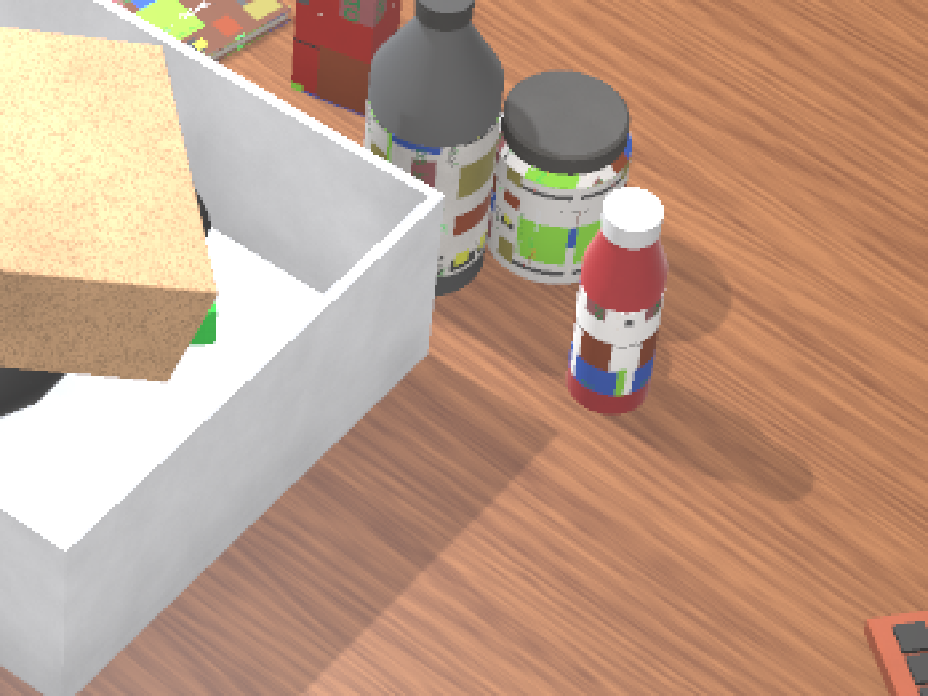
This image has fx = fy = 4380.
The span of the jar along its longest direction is 0.1 m.
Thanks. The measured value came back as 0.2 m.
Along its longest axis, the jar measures 0.2 m.
